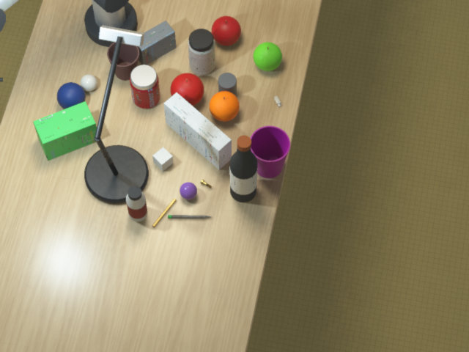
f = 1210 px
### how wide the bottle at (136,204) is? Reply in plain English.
It's about 0.04m across.

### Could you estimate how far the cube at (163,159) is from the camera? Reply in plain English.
About 2.73m from the camera.

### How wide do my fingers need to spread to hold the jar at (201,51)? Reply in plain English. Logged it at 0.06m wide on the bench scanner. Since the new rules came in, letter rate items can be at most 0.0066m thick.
0.06m

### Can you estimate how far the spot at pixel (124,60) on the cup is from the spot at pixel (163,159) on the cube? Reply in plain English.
It comes to 0.3m.

